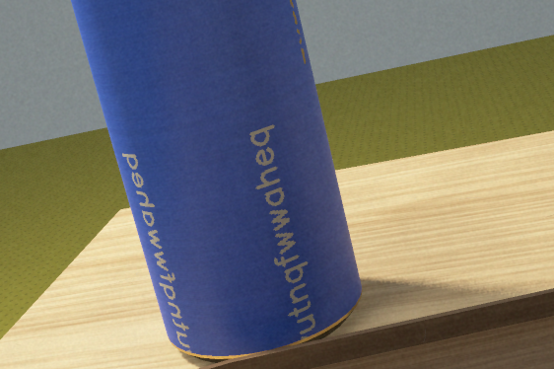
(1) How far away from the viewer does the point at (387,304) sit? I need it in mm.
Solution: 282 millimeters.
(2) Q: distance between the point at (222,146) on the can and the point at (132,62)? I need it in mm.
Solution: 34 millimeters.
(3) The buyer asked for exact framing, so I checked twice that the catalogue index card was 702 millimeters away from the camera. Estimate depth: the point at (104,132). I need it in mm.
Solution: 4937 millimeters.
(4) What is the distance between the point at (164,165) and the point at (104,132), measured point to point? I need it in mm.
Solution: 4794 millimeters.
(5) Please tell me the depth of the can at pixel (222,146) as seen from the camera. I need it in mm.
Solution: 242 millimeters.
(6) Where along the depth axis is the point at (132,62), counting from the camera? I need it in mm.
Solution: 239 millimeters.
